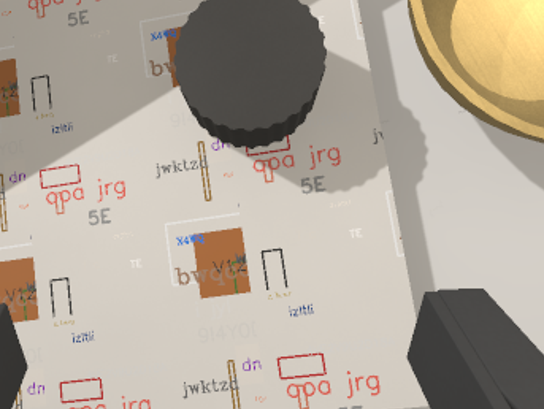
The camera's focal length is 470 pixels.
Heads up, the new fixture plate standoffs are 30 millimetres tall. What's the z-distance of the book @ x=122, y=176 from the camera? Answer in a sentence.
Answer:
Measured from the camera, the book @ x=122, y=176 is 163 millimetres away.
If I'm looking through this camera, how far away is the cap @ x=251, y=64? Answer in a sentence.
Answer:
Relative to the camera, the cap @ x=251, y=64 sits at a depth of 143 millimetres.
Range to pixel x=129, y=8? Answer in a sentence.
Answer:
Pixel x=129, y=8 sits 170 millimetres from the camera.
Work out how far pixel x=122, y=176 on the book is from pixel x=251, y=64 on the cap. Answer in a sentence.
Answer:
Going straight from pixel x=122, y=176 on the book to pixel x=251, y=64 on the cap covers 61 millimetres.
